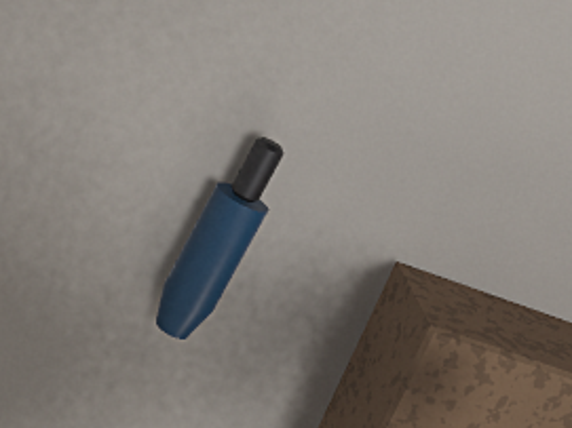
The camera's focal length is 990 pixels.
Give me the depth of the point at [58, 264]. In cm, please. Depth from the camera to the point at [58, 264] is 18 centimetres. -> 18
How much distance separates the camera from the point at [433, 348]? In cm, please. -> 16
